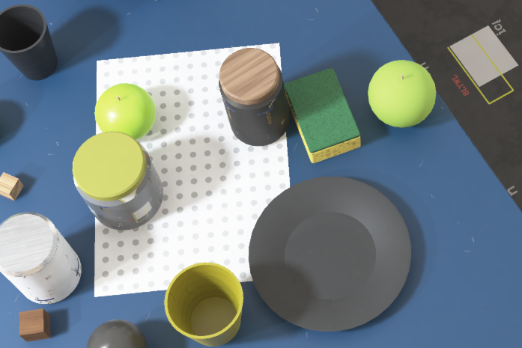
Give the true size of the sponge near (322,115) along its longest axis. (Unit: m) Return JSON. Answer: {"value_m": 0.11}
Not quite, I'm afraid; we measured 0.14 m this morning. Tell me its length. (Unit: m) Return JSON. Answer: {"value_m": 0.14}
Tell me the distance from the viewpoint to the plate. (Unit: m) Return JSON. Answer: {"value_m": 1.71}
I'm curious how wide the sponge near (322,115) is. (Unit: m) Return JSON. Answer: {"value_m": 0.09}
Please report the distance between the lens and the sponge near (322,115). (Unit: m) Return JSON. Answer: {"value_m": 1.77}
